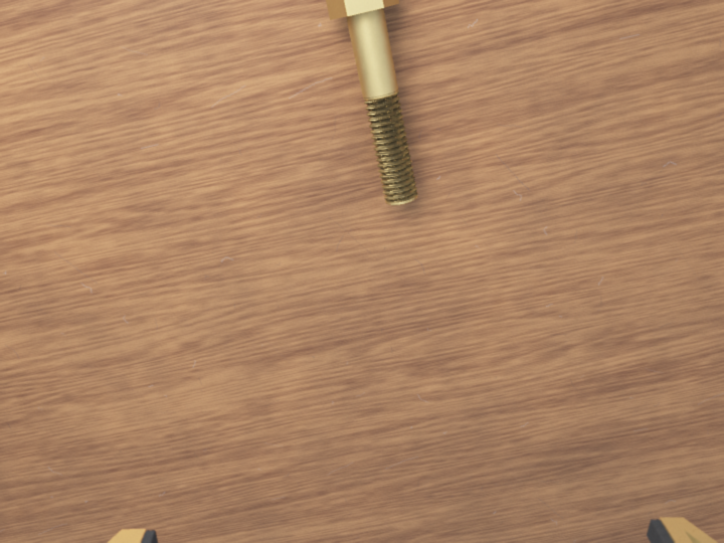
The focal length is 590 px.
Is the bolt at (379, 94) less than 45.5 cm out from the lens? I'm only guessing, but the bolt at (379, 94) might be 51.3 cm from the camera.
yes
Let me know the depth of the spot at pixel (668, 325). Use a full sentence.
The spot at pixel (668, 325) has a depth from the camera of 39.7 cm.
